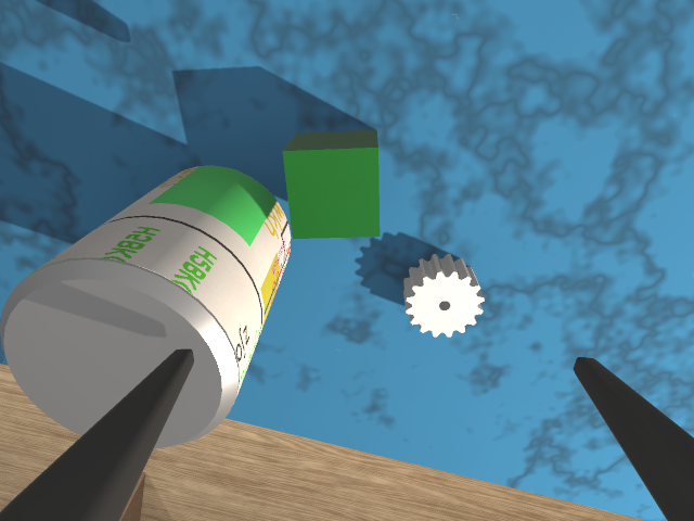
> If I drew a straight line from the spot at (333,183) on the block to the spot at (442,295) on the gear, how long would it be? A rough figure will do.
~3 inches
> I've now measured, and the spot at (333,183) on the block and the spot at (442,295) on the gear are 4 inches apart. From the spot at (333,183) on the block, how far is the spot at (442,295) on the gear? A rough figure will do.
4 inches
